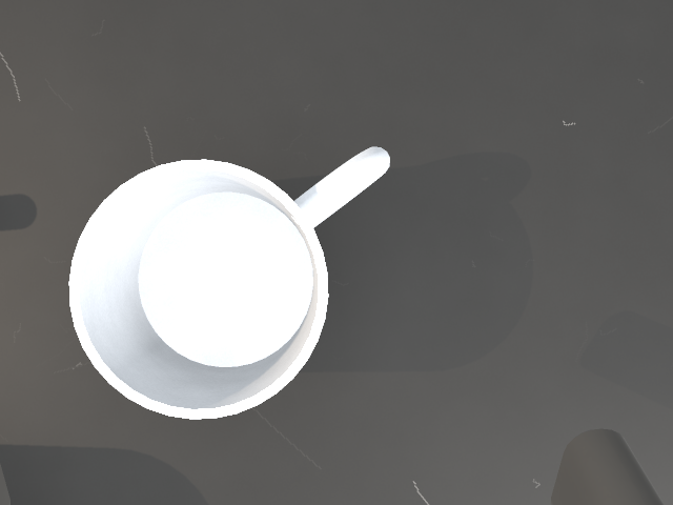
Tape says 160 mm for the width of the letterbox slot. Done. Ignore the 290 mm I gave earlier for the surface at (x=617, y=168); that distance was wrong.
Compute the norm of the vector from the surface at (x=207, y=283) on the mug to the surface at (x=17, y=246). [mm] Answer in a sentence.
The vector from the surface at (x=207, y=283) on the mug to the surface at (x=17, y=246) has a length of 81 mm.

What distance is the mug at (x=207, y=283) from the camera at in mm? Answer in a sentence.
The camera is separated from the mug at (x=207, y=283) by 271 mm.

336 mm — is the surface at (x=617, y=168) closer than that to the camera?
Yes

